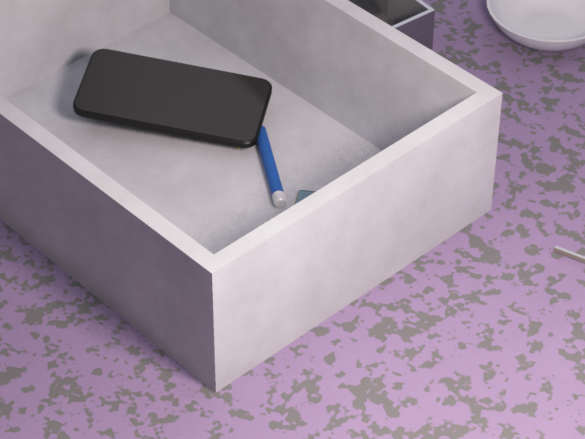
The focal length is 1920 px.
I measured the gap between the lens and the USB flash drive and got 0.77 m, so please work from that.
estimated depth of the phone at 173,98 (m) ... 1.6
